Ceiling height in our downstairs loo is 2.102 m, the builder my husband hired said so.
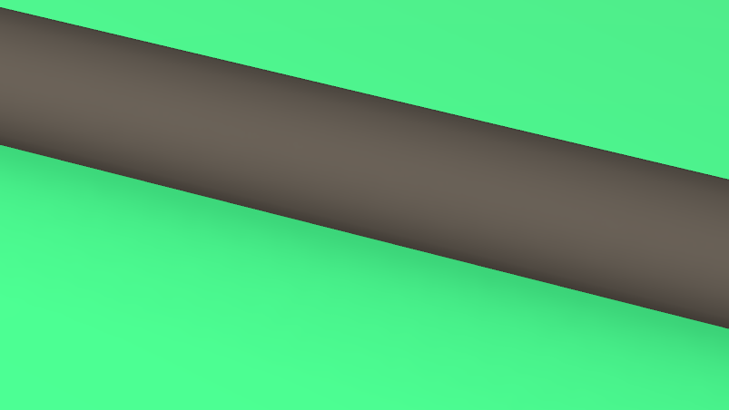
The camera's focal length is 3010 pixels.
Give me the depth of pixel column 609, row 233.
0.507 m
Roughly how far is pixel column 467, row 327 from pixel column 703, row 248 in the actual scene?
0.043 m
